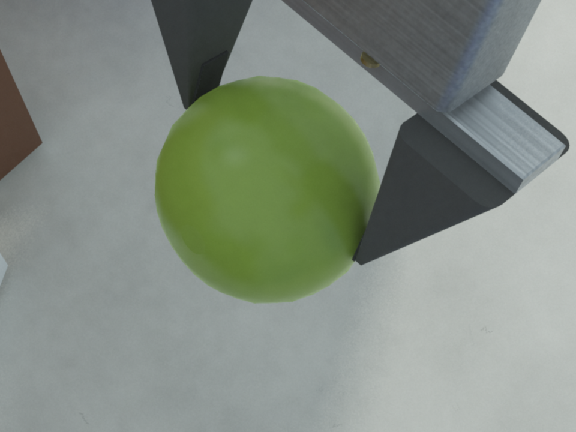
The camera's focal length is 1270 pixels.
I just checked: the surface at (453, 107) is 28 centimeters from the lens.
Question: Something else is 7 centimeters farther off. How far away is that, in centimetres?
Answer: 35

